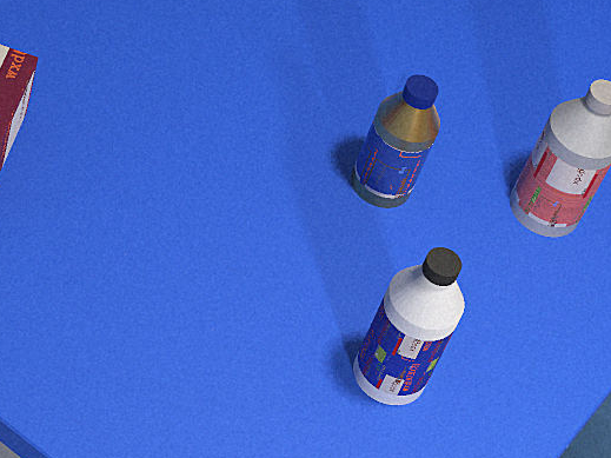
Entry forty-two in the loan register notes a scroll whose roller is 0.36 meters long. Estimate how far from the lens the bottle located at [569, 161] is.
1.86 meters
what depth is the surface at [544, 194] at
1.9 meters
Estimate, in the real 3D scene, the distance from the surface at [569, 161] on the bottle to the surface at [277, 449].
0.39 meters
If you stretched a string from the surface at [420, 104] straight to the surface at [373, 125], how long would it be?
0.06 meters
